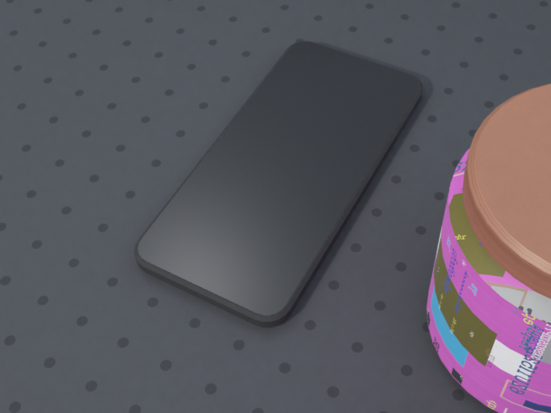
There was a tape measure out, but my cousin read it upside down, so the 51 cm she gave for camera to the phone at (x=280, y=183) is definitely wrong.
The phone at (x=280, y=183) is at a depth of 35 cm.
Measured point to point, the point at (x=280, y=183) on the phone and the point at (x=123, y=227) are 7 cm apart.
